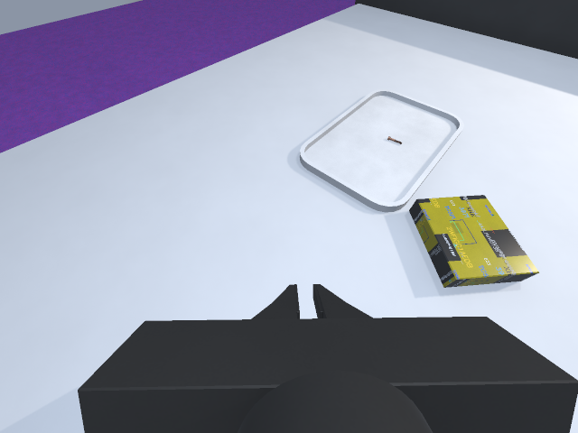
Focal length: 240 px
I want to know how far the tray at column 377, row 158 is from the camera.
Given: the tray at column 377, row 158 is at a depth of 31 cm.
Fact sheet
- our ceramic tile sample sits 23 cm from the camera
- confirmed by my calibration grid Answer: 31 cm.
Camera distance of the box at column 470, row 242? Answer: About 22 cm.
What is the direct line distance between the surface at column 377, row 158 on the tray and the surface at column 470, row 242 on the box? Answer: About 14.2 cm.
